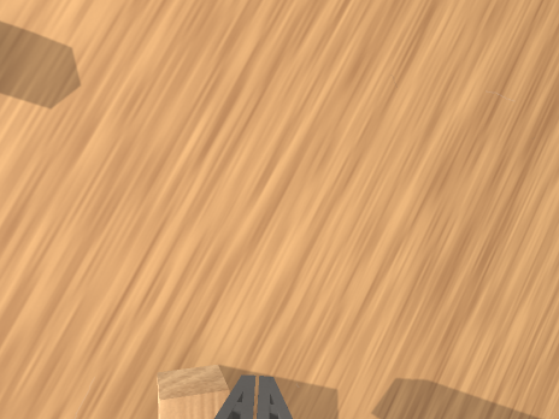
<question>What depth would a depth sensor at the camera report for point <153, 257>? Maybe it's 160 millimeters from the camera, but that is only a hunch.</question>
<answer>137 millimeters</answer>
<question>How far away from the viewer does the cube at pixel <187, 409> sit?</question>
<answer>122 millimeters</answer>
